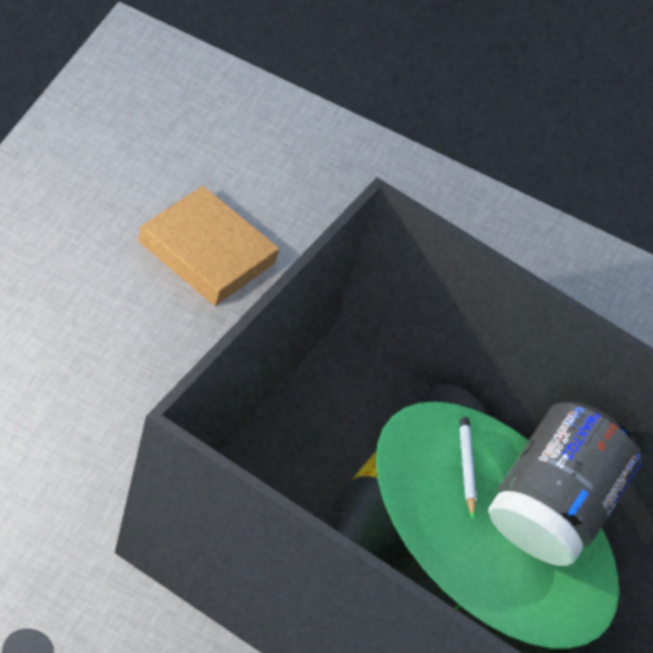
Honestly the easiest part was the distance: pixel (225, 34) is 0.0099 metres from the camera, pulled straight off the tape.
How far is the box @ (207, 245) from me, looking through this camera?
1.72 metres
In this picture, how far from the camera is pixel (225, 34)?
That 0.0099 metres doesn't fit this picture. I'd estimate 3.01 metres.
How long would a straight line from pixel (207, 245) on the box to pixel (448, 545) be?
0.36 metres
